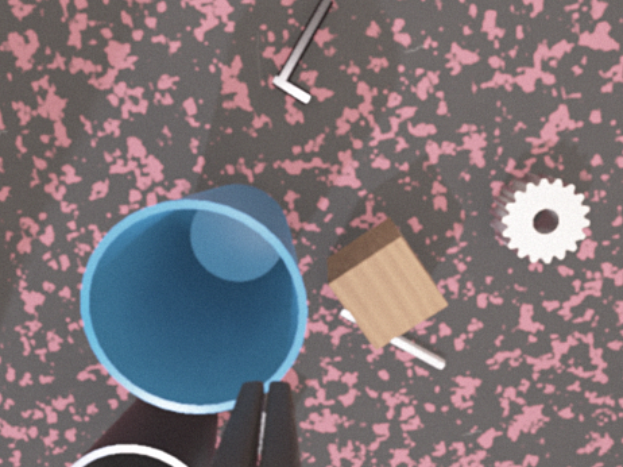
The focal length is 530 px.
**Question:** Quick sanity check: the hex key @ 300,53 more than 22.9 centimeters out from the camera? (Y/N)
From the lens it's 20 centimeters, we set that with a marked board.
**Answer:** N

